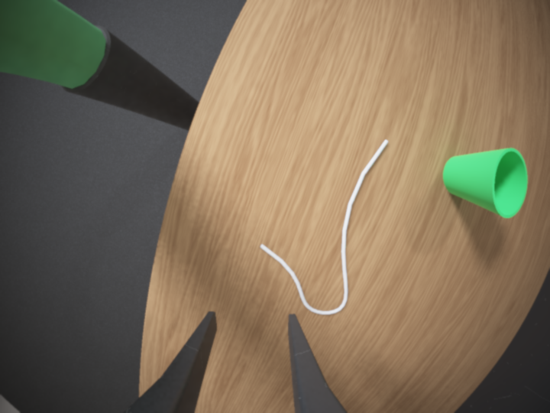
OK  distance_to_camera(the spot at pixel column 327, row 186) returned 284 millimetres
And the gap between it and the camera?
284 millimetres
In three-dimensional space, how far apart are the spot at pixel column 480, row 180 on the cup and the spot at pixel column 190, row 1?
1225 millimetres
